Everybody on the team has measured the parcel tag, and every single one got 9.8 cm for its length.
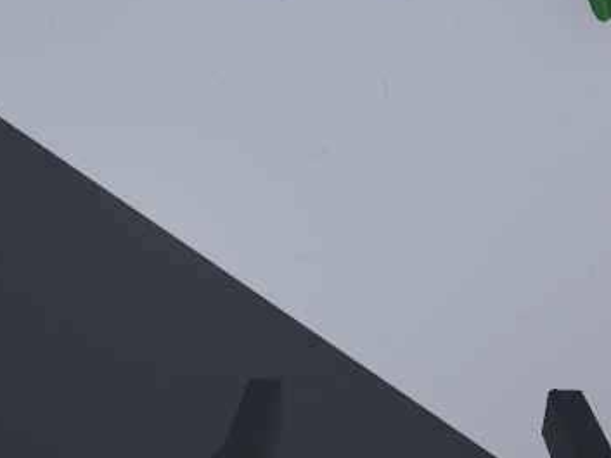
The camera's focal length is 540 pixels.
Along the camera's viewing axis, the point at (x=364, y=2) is 30.3 cm out.
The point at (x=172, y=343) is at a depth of 126.4 cm.
